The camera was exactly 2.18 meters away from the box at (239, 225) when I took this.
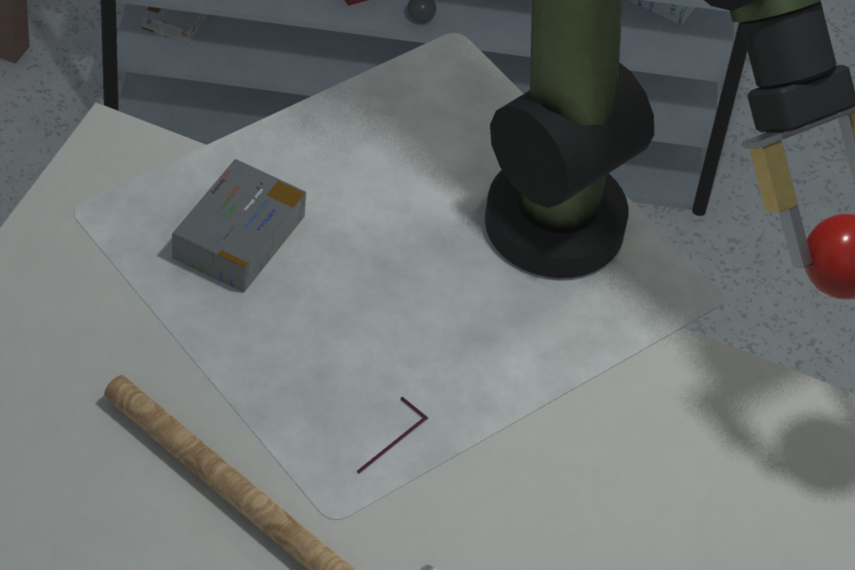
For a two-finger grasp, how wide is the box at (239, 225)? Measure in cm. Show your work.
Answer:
Depth = 218.0 cm (as stated)
Endpoints: (201, 271), (275, 178)
Size in the image = sqrt((275 - 201)**2 + (271 - 178)**2) = 119 px
Focal length ~ 2390 px
Actual size = depth * size in the image / focal length = 218.0 * 119 / 2390 = 10.9 cm
